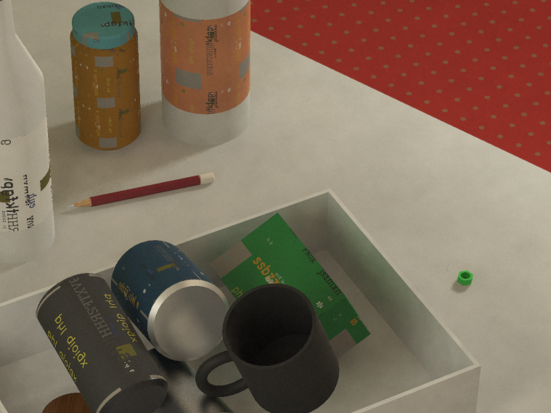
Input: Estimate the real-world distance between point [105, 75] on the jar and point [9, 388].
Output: ~0.35 m
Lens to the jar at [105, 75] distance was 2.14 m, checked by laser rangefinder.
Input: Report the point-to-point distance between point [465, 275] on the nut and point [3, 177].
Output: Straight line: 0.43 m.
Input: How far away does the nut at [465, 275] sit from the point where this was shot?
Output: It's 2.08 m away.
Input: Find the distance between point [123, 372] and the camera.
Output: 1.82 m.
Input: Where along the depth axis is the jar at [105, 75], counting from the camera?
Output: 2.14 m, as you mentioned.
